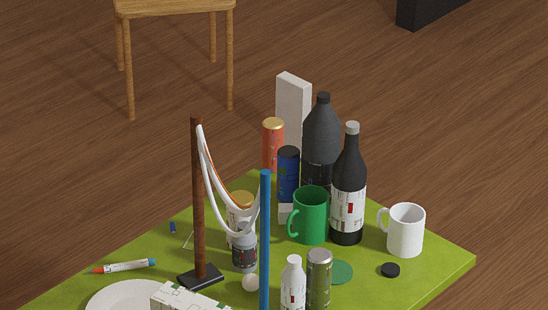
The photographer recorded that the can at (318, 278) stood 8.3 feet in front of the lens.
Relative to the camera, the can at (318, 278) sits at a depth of 8.3 feet.
